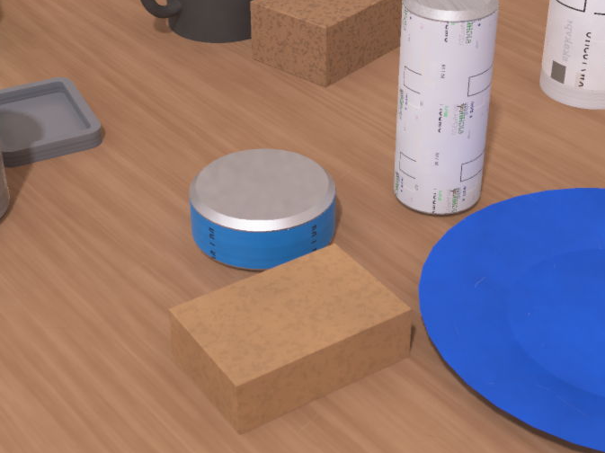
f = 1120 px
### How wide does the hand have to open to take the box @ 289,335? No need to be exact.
7 cm.

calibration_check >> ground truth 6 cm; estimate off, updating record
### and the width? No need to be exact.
6 cm.

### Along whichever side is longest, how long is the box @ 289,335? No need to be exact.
9 cm.

